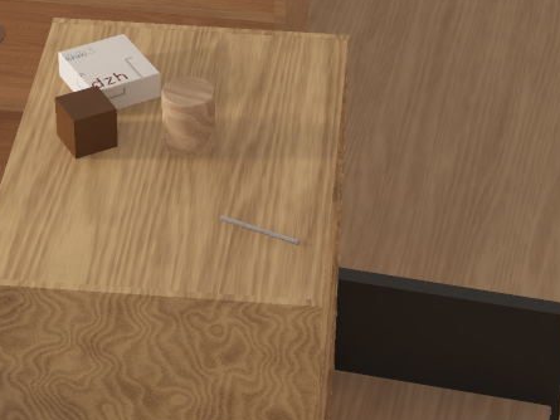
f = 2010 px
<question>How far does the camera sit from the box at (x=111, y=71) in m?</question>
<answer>1.86 m</answer>
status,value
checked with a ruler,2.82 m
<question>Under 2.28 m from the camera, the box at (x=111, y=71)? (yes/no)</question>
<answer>no</answer>
